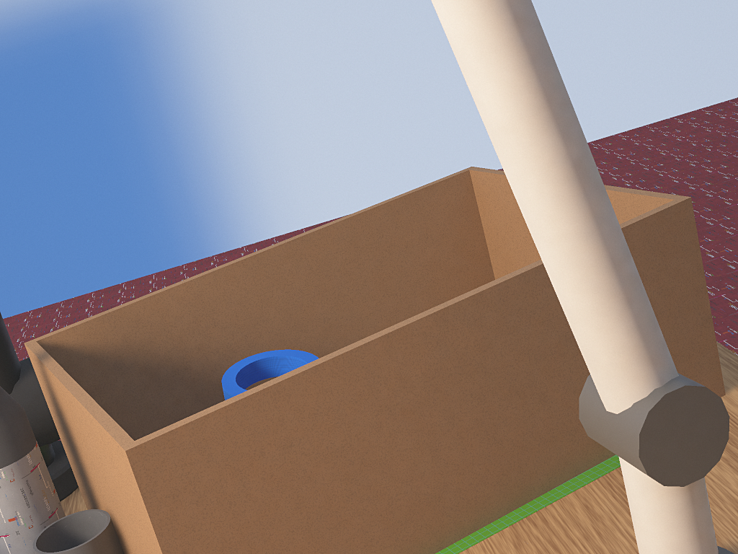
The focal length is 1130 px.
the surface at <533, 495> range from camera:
108.9 centimeters.
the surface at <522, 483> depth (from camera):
108.1 centimeters.
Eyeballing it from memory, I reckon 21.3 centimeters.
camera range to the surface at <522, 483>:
108.1 centimeters.
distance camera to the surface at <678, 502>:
81.4 centimeters.
